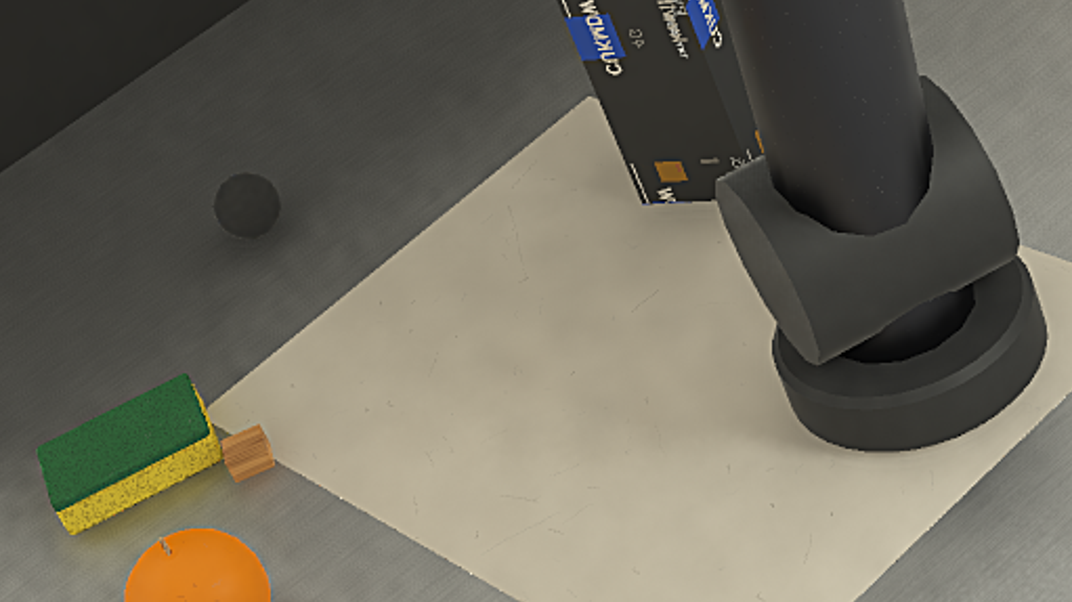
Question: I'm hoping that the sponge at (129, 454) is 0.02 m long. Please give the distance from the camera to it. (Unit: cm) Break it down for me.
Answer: Actual size ≈ 9.2 cm
Edge pixels: (48, 495), (205, 414)
Size in pixels = √((205 - 48)² + (495 - 414)²) = 177 px
Focal length ≈ 2740 px
Depth = focal length × actual size / size in pixels = 2740 × 9.2 / 177 = 142.4 cm
